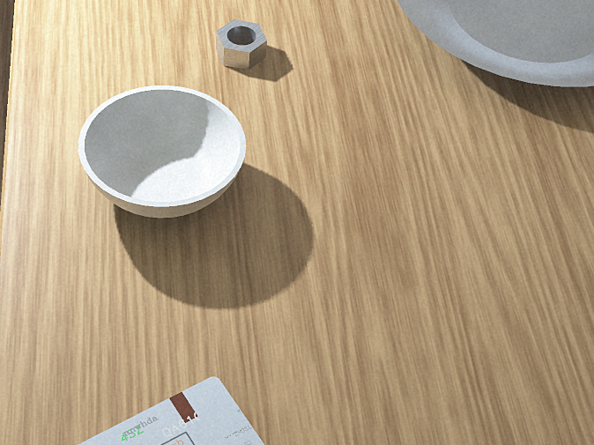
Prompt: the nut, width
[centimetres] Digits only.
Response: 2.8

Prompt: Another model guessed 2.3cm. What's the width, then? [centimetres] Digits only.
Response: 2.8

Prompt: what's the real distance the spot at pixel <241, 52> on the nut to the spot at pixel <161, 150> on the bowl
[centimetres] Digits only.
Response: 8.1

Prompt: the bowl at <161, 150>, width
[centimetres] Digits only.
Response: 8.1

